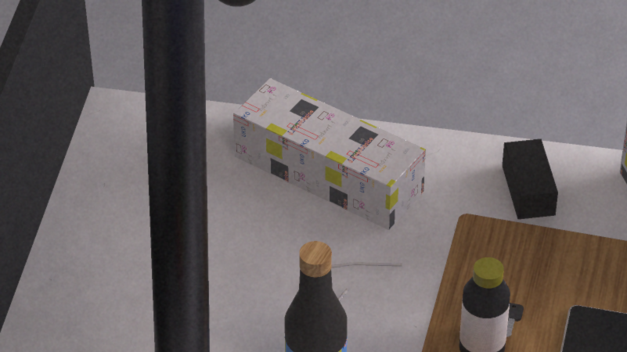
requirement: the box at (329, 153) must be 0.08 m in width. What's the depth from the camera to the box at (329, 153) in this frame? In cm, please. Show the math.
Physical span ≈ 9.5 cm
Edges: (309, 192), (346, 113)
Span in pixels = √((346 − 309)² + (192 − 113)²) = 87 px
Focal length ≈ 2100 px
Distance = focal length × physical span / span in pixels = 2100 × 9.5 / 87 = 229.3 cm
